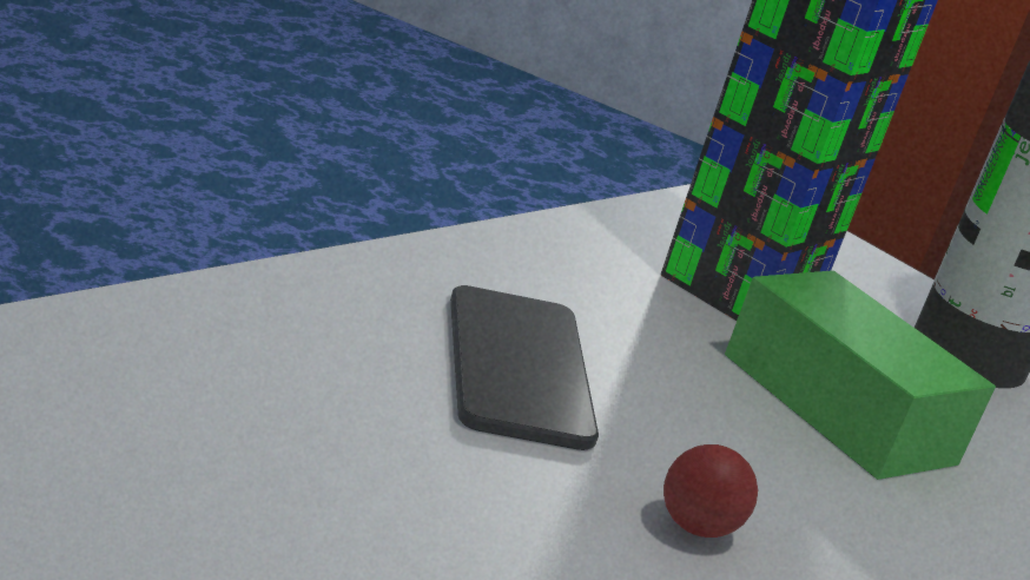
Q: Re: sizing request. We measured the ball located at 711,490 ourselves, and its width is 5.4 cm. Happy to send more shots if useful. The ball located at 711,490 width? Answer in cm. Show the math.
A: Actual size = 5.4 cm (your figure)
There's nothing to calculate: the width is 5.4 cm.
